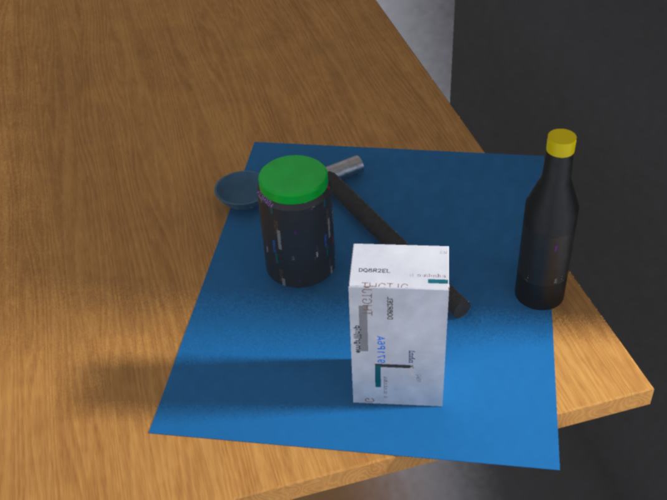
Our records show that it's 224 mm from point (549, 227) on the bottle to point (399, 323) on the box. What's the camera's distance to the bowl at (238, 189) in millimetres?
1302 mm
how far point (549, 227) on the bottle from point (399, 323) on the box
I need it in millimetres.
224 mm
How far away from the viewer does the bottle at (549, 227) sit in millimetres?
1019 mm
